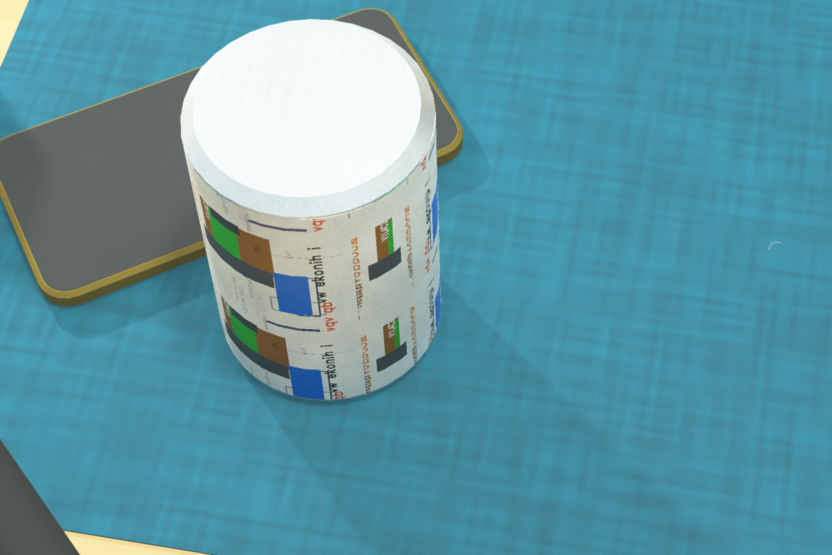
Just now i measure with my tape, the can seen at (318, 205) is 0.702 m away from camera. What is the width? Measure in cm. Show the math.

Depth = 70.2 cm (given)
Opposite edges: (198, 214), (437, 206)
Size in pixels = √((437 − 198)² + (214 − 206)²) = 239 px
Focal length ≈ 1800 px
Physical size = depth × size in pixels / focal length = 70.2 × 239 / 1800 = 9.3 cm
